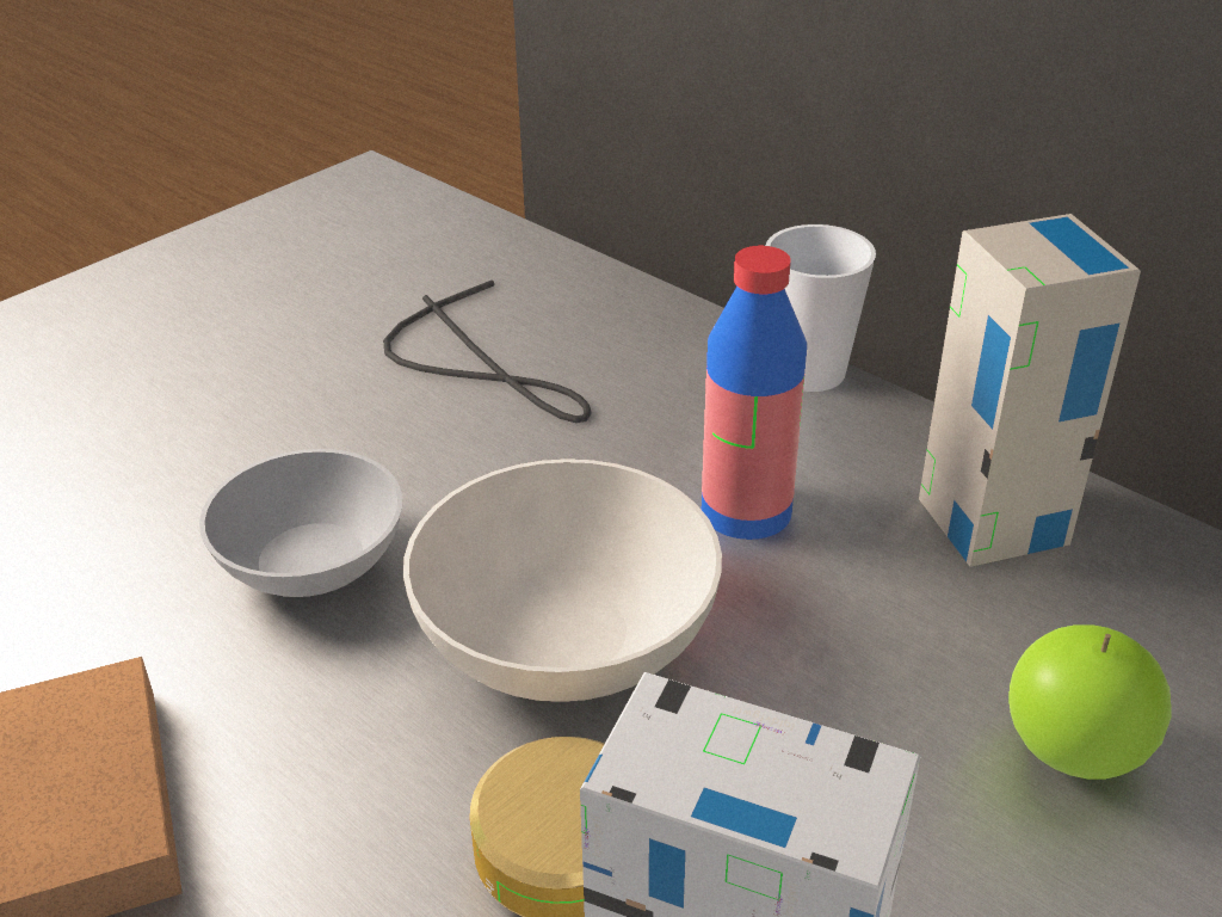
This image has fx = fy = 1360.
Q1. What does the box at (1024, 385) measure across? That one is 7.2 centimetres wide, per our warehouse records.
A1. 7.2 centimetres

